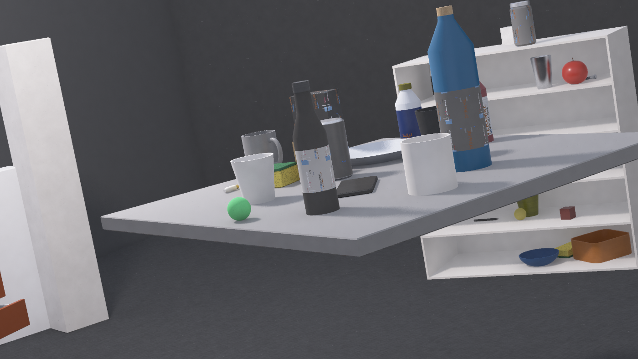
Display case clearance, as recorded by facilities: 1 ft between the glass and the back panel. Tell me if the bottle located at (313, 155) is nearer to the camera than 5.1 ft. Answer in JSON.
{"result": false}
